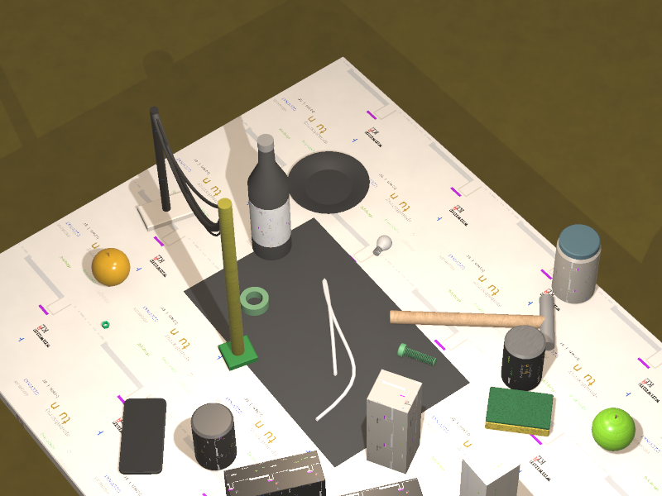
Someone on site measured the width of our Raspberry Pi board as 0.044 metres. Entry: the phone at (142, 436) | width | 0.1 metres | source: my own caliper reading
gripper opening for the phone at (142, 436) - 0.1 metres
